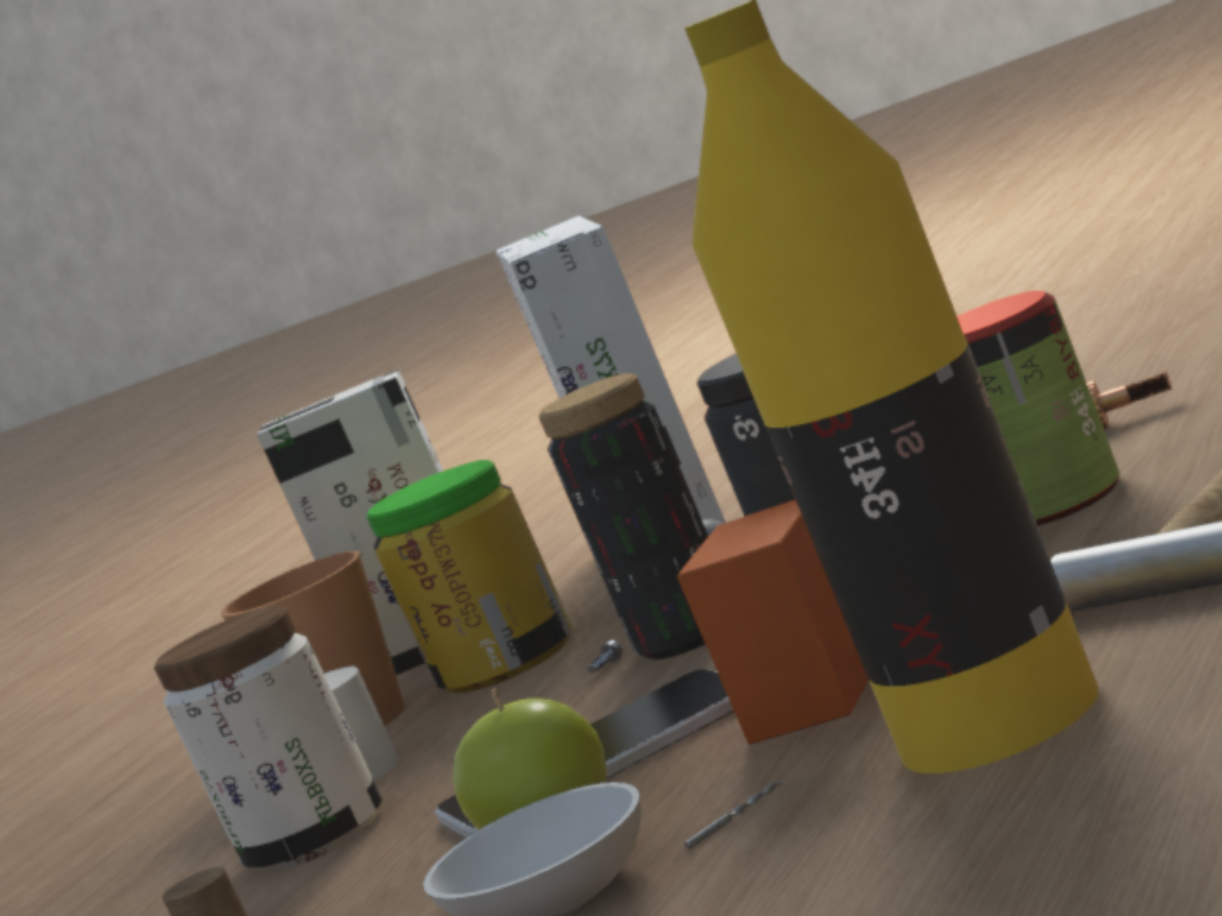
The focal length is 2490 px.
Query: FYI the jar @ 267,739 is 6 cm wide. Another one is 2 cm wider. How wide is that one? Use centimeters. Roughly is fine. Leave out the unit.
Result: 8
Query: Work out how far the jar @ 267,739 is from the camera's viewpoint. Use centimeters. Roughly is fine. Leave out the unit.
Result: 97
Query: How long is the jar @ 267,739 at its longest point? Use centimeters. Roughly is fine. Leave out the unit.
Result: 10
